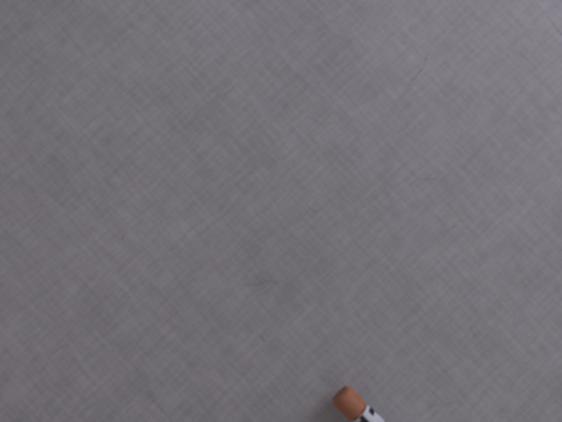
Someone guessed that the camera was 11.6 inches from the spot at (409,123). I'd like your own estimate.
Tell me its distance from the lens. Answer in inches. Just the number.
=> 9.8
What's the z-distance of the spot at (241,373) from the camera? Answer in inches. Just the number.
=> 9.3
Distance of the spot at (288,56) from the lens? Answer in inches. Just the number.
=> 9.7
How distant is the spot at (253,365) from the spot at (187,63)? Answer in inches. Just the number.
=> 5
